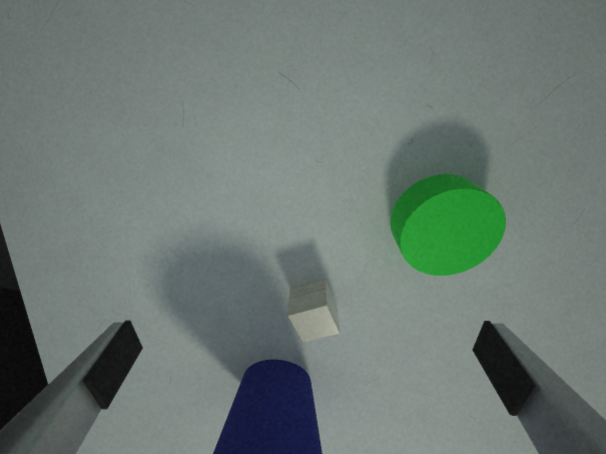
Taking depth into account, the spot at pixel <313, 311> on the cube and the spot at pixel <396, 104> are 5 inches apart.
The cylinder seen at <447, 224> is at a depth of 6 inches.
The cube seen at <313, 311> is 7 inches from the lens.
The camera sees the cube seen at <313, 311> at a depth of 7 inches.
